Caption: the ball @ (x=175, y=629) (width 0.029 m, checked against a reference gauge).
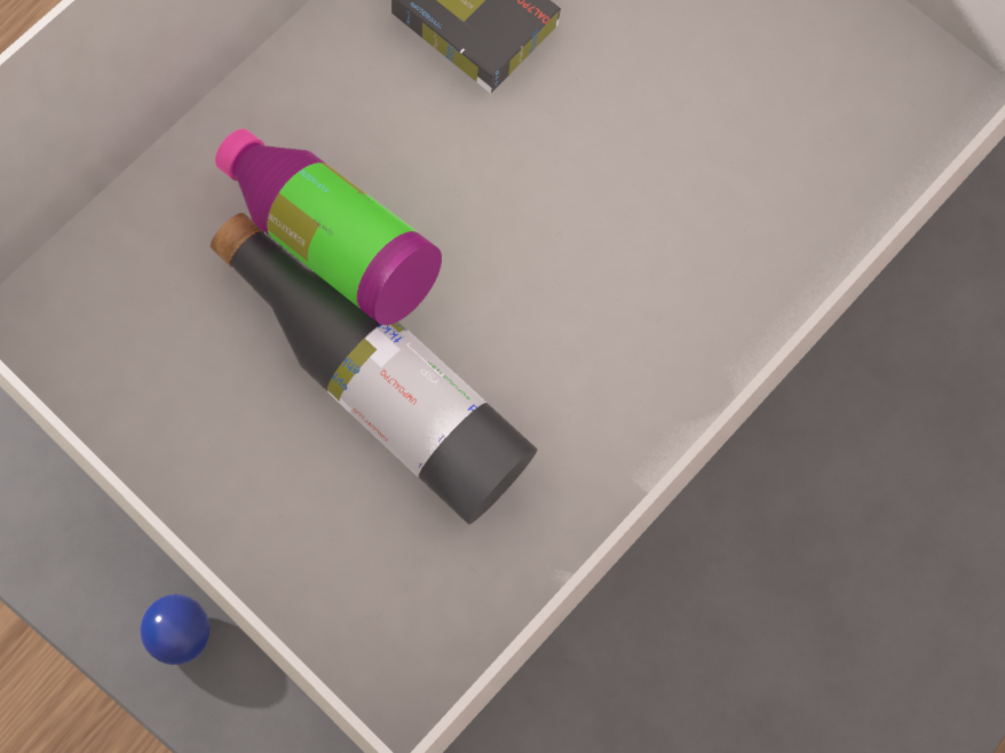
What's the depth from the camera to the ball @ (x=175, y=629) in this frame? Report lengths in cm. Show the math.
Real size ≈ 2.9 cm (your figure)
Edges: (150, 653), (200, 604)
Size in pixels = √((200 - 150)² + (653 - 604)²) = 70 px
Focal length ≈ 1710 px
Distance = focal length × real size / size in pixels = 1710 × 2.9 / 70 = 70.8 cm
